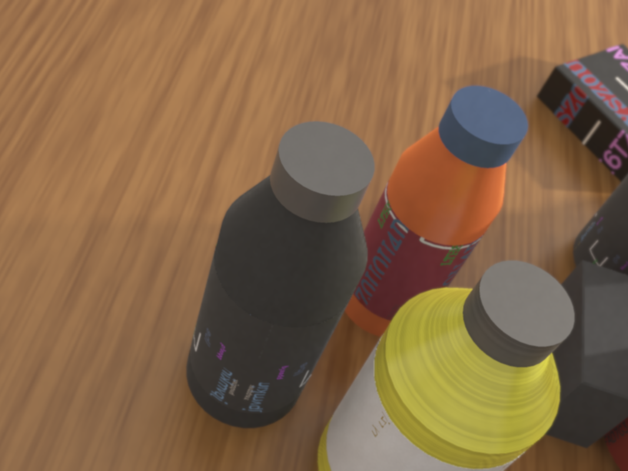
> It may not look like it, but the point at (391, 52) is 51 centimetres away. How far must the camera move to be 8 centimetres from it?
43 centimetres
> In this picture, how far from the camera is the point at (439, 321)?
Approx. 26 centimetres
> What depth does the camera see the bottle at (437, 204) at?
Approx. 31 centimetres
